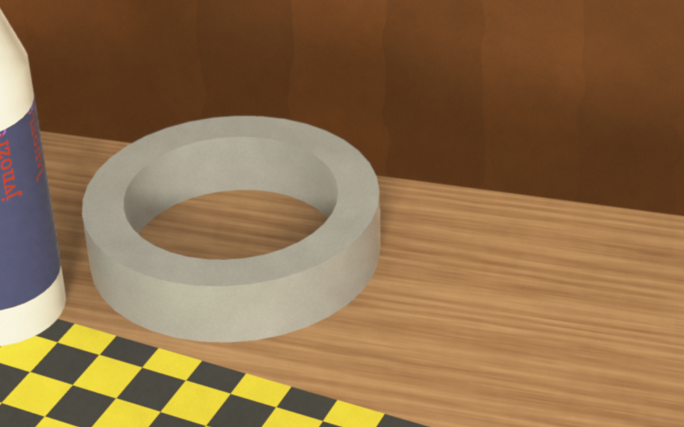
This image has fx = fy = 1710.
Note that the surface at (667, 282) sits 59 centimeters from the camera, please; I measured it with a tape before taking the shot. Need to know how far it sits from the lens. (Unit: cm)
59 centimeters, going by the figure you gave.
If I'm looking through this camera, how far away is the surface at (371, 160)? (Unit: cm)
That's 93.7 centimeters.
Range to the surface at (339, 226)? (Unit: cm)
Depth: 58.2 centimeters.
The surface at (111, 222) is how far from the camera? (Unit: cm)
It's 58.8 centimeters away.
